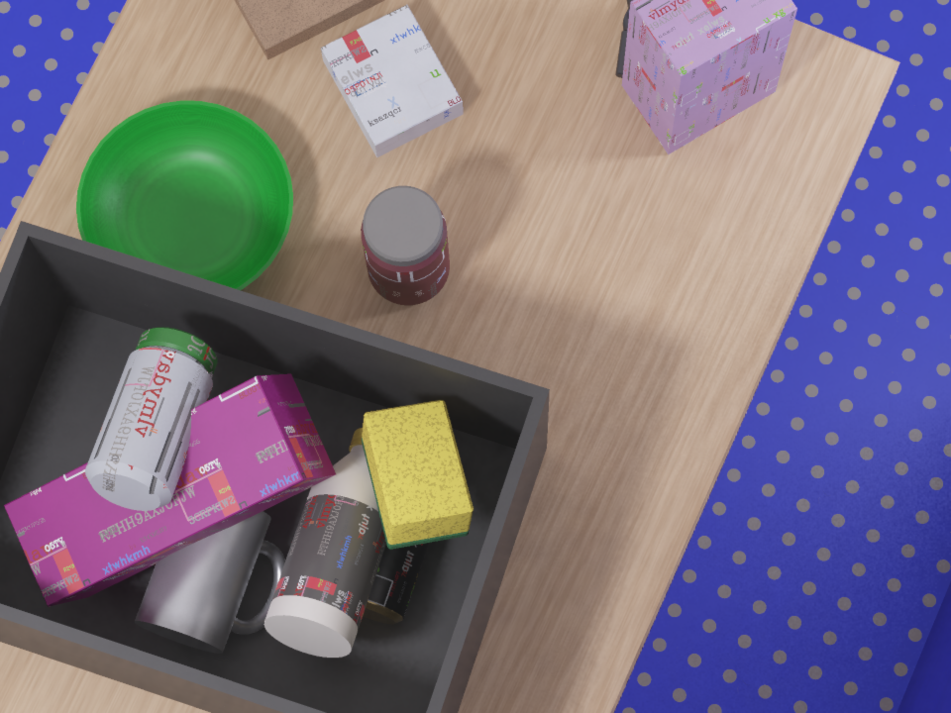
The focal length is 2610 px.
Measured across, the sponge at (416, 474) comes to 0.06 m.
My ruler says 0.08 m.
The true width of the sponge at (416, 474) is 0.08 m.
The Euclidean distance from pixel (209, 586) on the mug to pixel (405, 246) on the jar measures 0.36 m.
